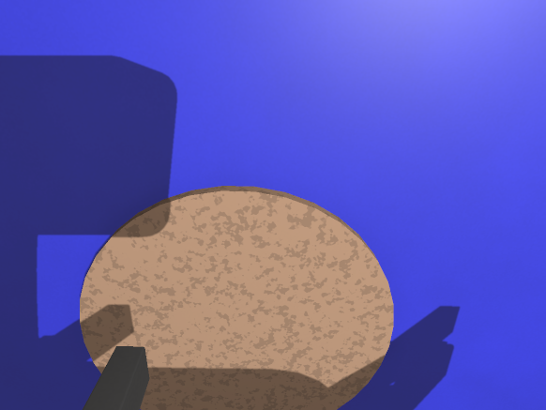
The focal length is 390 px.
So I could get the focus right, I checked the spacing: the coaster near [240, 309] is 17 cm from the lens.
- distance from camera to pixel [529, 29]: 13 cm
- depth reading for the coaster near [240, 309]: 17 cm
